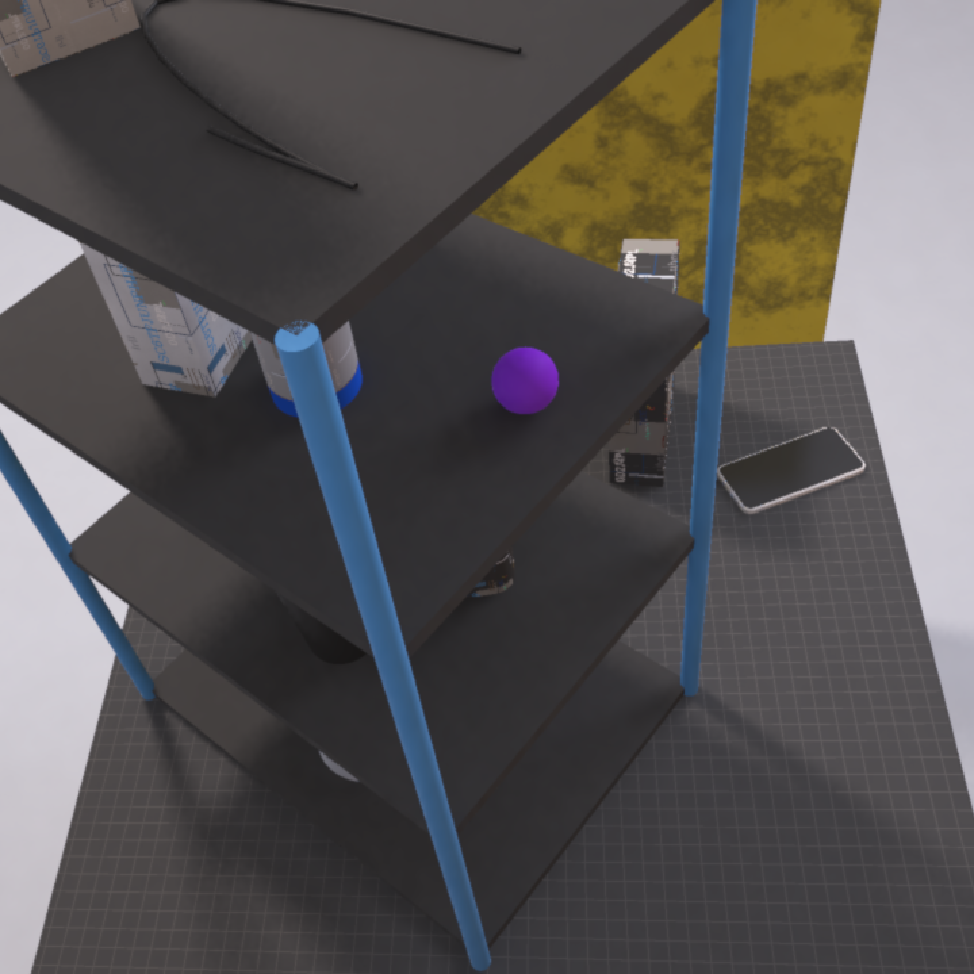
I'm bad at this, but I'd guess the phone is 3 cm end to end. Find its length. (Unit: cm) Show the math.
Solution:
Distance ~ 123.4 cm
Edge pixels: (729, 492), (850, 448)
Span in pixels = sqrt((850 - 729)**2 + (492 - 448)**2) = 129 px
Focal length ~ 1160 px
True span = distance * span in pixels / focal length = 123.4 * 129 / 1160 = 13.7 cm
